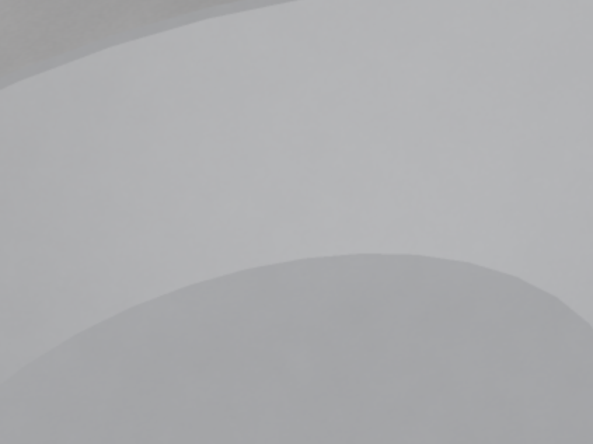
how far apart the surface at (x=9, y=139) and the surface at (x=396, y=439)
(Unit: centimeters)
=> 7.1
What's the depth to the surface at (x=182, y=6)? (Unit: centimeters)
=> 37.5
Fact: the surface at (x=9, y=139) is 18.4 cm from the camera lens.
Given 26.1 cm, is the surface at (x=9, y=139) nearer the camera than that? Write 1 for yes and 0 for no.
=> 1
